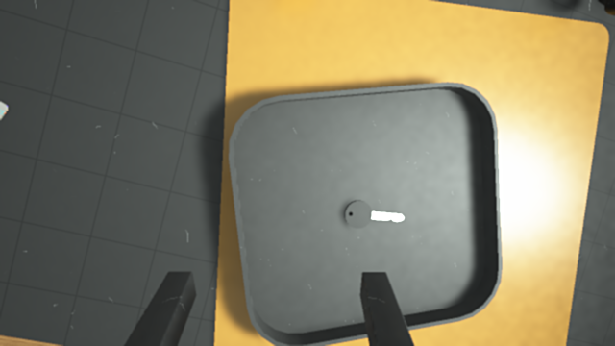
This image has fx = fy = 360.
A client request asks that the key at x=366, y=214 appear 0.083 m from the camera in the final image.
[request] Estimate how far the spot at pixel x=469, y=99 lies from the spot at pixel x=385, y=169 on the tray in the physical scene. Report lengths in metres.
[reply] 0.106
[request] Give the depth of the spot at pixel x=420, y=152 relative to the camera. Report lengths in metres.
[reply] 0.351
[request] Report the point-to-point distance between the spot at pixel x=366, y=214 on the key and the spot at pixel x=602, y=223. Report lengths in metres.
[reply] 0.274
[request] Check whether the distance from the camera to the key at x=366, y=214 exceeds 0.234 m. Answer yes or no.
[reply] yes
